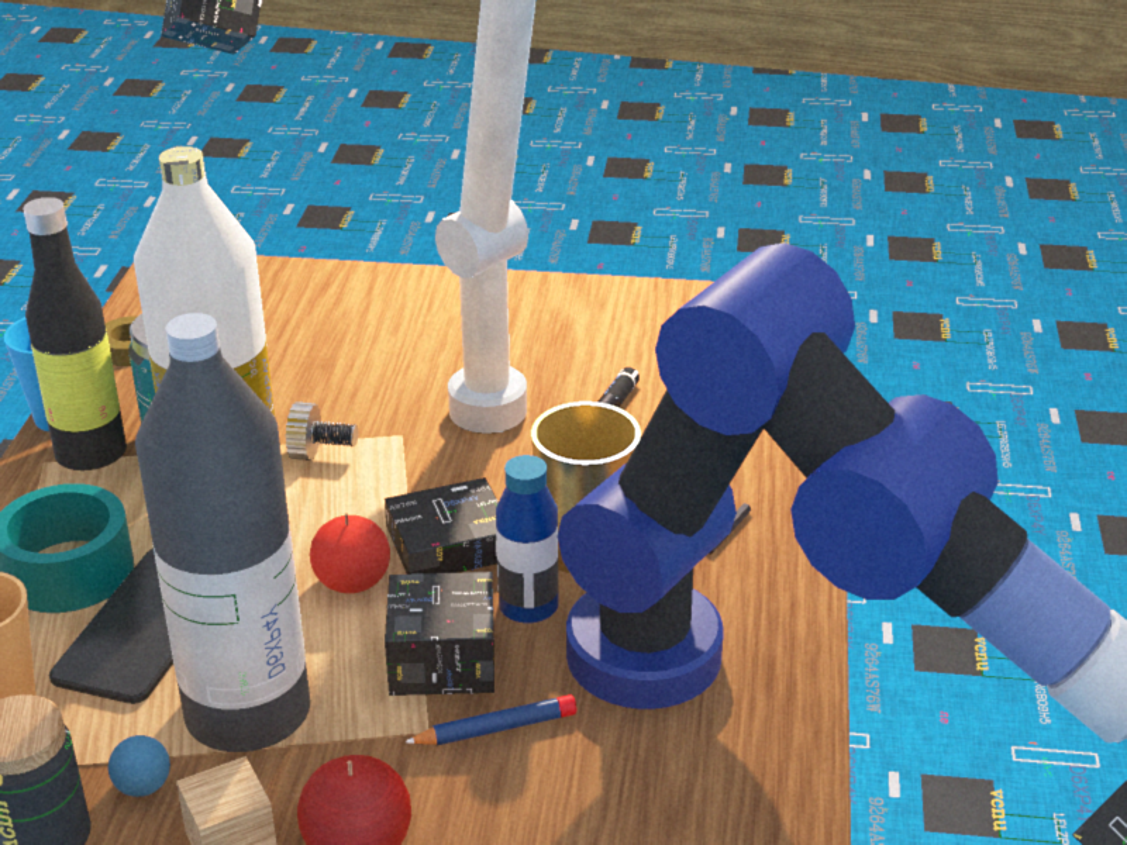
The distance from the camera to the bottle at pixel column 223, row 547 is 1.079 m.
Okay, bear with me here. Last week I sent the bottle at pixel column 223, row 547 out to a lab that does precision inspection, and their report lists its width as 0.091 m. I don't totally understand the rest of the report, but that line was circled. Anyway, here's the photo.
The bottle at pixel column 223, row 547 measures 0.091 m across.
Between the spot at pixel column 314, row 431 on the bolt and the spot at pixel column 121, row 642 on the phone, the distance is 0.283 m.
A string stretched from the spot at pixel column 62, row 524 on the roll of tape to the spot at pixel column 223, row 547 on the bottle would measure 0.356 m.
